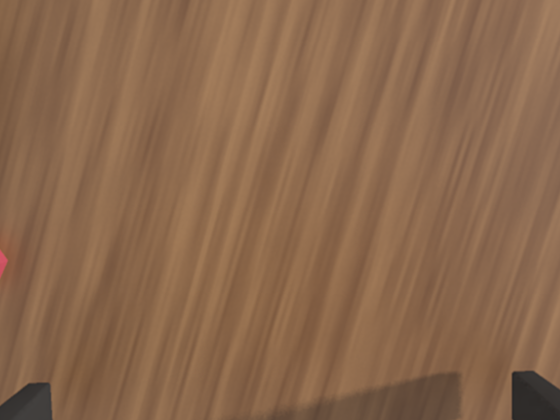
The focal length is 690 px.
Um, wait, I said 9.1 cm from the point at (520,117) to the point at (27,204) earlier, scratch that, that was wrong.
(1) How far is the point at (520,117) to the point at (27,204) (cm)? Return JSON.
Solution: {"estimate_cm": 12.3}
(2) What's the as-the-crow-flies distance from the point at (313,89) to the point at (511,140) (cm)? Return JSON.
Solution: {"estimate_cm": 5}
